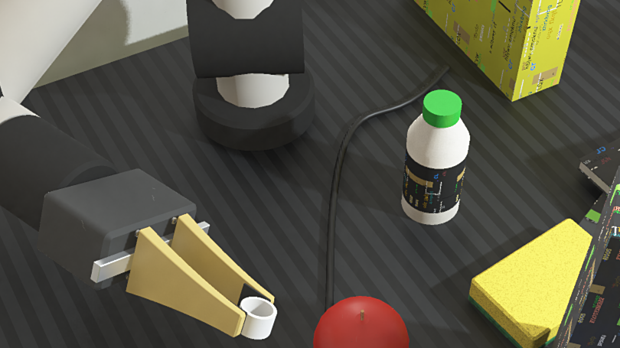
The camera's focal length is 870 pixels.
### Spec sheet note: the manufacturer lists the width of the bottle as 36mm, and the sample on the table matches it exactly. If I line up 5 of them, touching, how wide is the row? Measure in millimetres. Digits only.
180

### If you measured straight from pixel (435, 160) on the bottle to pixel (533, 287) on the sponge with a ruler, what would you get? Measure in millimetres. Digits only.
93

